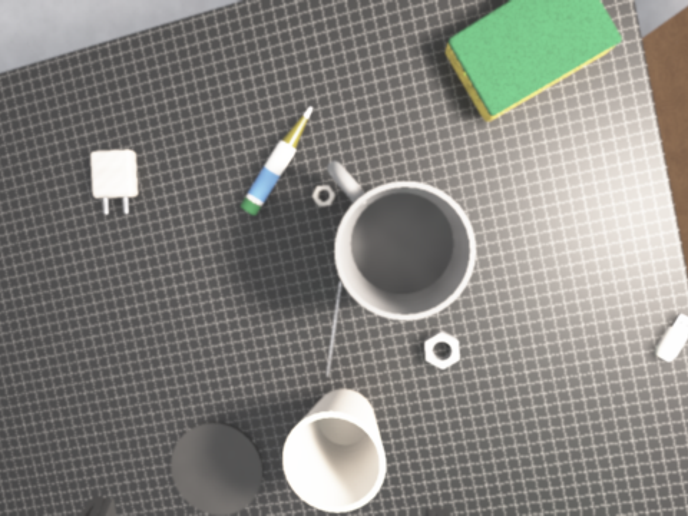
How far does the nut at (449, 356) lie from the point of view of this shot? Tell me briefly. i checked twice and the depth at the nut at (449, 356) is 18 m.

18 m can't be right. It looks like about 18.5 in.

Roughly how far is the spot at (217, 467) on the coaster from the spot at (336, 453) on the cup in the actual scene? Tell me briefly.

roughly 4.5 in

